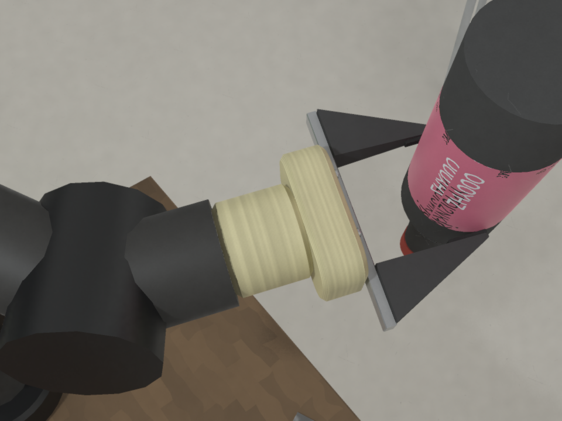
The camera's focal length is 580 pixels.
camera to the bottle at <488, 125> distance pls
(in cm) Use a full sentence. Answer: In camera coordinates, the bottle at <488, 125> has a depth of 22cm.
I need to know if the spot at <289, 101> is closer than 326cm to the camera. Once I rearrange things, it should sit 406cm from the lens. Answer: Yep
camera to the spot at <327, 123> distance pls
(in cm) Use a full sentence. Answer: Relative to the camera, the spot at <327, 123> sits at a depth of 33cm.
